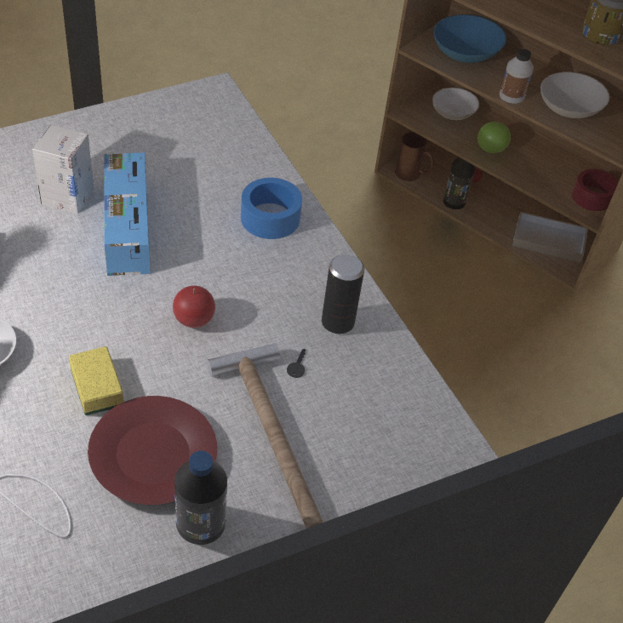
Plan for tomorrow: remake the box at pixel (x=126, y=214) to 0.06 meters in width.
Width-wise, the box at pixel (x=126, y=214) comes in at 0.07 meters.
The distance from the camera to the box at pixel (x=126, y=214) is 1.68 meters.
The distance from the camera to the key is 1.56 meters.
